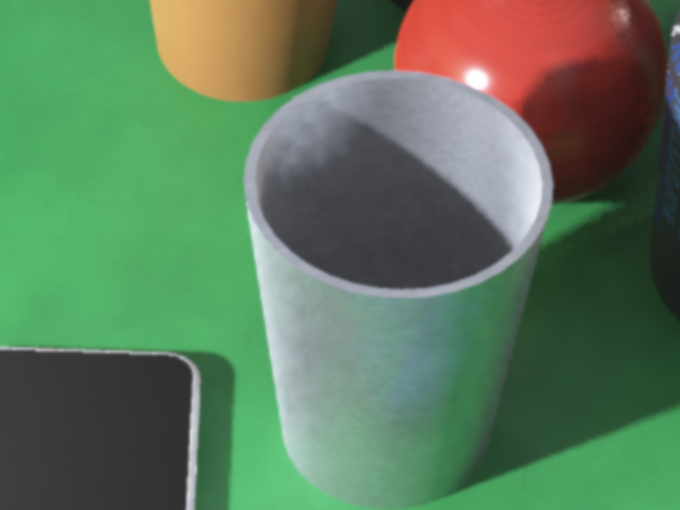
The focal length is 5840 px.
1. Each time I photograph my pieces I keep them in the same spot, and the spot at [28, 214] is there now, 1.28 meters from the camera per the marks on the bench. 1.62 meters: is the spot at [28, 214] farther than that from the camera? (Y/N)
N
